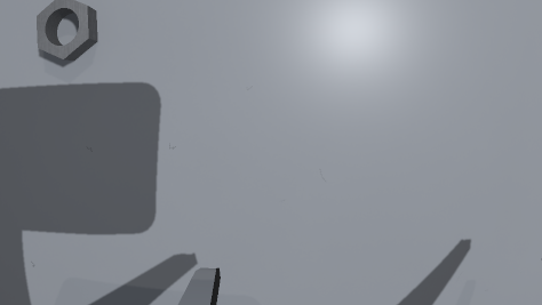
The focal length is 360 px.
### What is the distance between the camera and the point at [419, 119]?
11.3 cm.

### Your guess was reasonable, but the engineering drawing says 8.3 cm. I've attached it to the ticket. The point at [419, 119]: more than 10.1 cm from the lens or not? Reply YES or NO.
NO.

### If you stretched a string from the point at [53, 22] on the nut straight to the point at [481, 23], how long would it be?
10.3 cm.

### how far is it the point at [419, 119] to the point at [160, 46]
6.2 cm.

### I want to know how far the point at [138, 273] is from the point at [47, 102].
4.5 cm.

